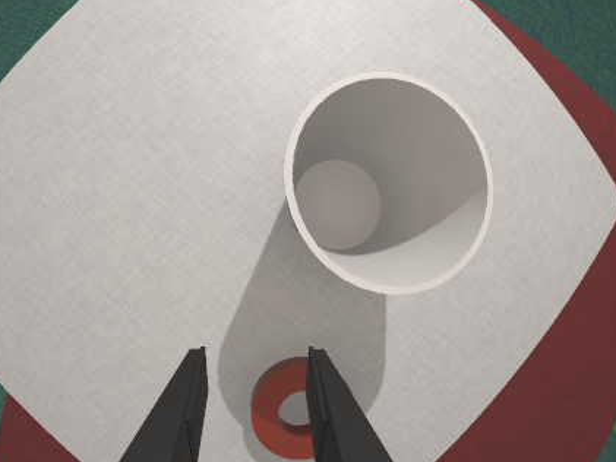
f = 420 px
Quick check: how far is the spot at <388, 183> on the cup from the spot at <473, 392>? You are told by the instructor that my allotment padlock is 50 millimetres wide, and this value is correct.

Around 165 millimetres.

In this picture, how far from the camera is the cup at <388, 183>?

Roughly 250 millimetres from the viewpoint.

